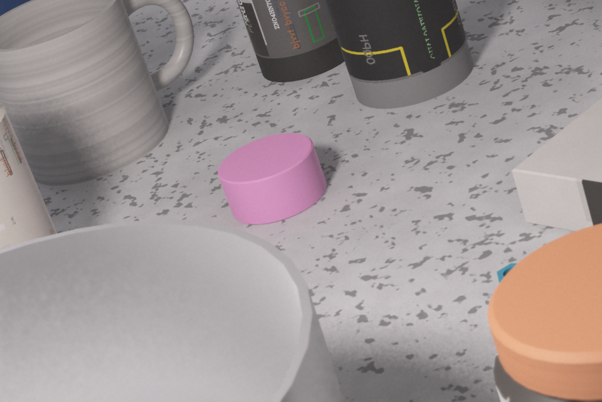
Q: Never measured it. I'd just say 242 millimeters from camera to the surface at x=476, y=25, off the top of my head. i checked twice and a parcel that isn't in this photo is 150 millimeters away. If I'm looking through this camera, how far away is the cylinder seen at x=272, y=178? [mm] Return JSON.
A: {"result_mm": 792}
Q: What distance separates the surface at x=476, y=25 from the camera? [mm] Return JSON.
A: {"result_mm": 940}
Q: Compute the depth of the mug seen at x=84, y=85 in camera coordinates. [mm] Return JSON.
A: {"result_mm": 893}
